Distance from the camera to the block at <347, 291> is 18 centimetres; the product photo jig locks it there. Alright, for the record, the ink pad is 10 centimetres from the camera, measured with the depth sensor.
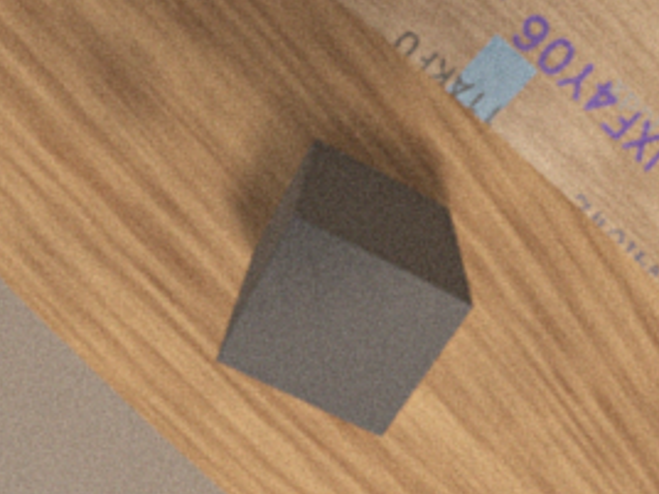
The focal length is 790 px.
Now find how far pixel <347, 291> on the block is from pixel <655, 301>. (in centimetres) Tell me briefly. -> Straight-line distance, pixel <347, 291> on the block to pixel <655, 301>: 12 centimetres.
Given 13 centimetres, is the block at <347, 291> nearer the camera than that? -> No.
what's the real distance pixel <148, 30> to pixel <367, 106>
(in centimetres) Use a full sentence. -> The segment joining pixel <148, 30> and pixel <367, 106> has a length of 7 centimetres.
